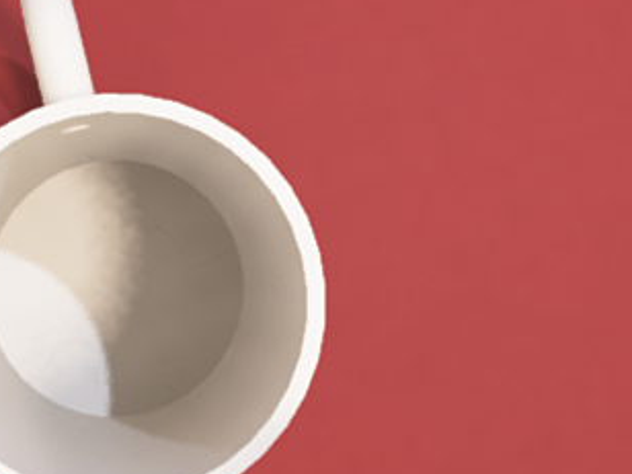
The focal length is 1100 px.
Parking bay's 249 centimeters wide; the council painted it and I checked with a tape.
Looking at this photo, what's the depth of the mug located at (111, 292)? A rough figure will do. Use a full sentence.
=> Relative to the camera, the mug located at (111, 292) sits at a depth of 29 centimeters.
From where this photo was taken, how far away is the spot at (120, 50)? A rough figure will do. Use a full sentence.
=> The depth at the spot at (120, 50) is 30 centimeters.
